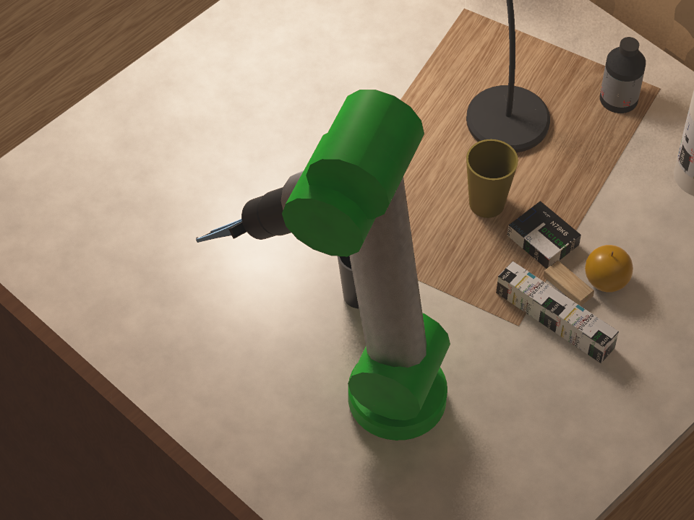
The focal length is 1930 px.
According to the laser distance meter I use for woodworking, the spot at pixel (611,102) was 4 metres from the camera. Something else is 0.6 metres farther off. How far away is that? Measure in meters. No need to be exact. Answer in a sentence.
That would be 4.6 metres.
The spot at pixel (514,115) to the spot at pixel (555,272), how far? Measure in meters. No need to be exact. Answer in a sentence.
I get 0.4 metres.
